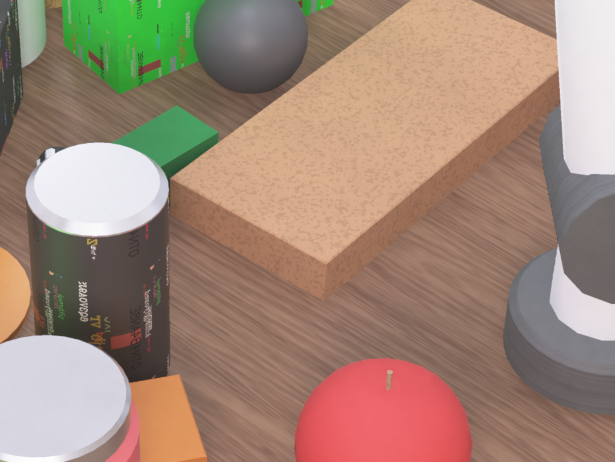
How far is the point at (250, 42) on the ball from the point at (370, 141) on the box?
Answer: In the real scene, the point at (250, 42) on the ball and the point at (370, 141) on the box are separated by 92 millimetres, point to point.
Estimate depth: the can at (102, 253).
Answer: The range from the camera to the can at (102, 253) is 933 millimetres.
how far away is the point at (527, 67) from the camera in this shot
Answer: The depth at the point at (527, 67) is 1187 millimetres.
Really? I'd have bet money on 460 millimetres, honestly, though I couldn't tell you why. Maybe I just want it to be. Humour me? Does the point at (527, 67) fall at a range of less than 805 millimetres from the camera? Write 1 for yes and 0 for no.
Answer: 0
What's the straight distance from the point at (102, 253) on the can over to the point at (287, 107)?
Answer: The straight-line distance between the point at (102, 253) on the can and the point at (287, 107) is 245 millimetres.
